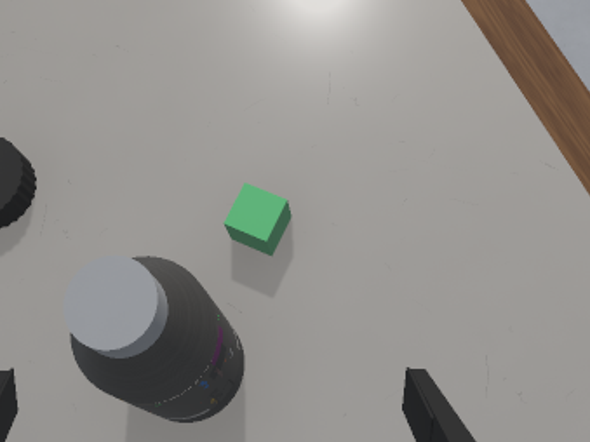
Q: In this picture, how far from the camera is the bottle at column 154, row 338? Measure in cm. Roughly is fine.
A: 23
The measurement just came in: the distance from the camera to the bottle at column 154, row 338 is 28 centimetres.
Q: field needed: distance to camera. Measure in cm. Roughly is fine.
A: 28
